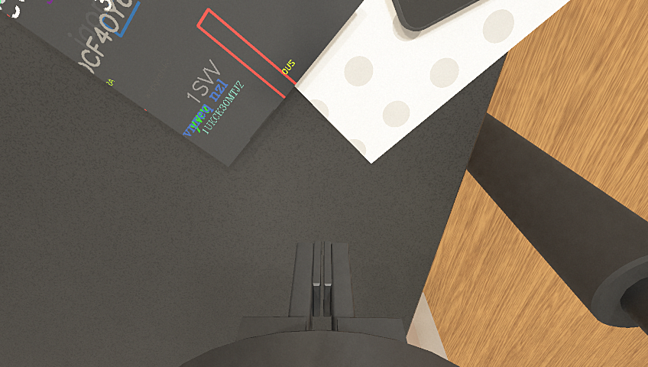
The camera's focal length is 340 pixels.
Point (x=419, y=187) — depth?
The depth is 25.1 centimeters.

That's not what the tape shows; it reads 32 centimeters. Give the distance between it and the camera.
The stated value is 32 centimeters.

